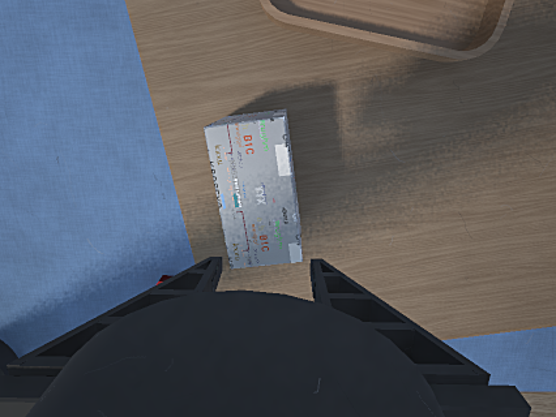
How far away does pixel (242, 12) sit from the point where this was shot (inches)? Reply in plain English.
Pixel (242, 12) sits about 8.9 in away.
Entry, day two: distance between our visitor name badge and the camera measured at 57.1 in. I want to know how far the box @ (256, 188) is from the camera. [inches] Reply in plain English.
The depth is 7.9 in.
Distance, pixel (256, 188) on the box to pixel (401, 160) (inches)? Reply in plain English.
It comes to 5 in.
